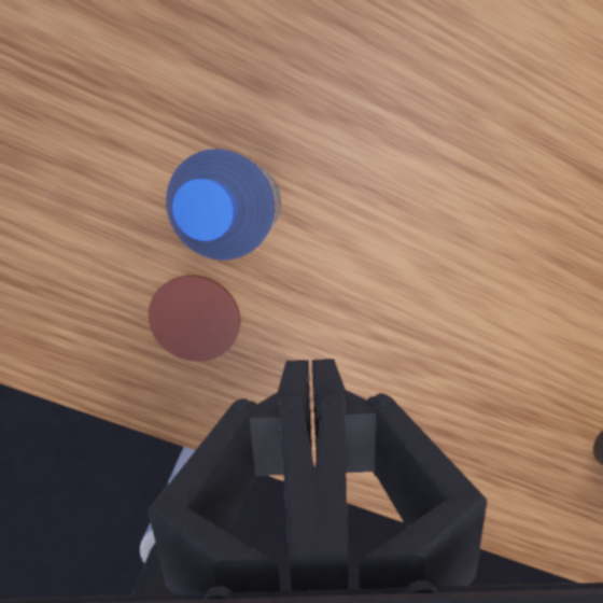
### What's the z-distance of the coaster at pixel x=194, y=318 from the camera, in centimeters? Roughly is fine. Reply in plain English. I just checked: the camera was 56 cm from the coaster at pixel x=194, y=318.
The depth is 56 cm.

